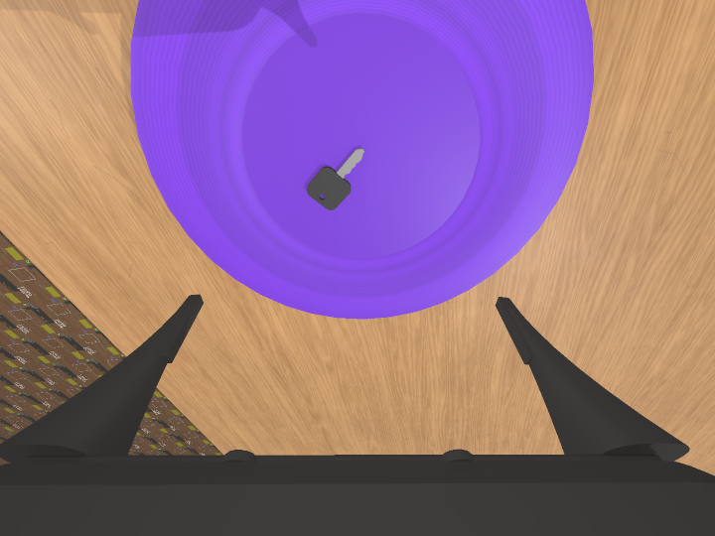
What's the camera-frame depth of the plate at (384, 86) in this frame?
170 mm

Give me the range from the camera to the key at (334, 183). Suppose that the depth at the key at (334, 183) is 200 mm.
200 mm

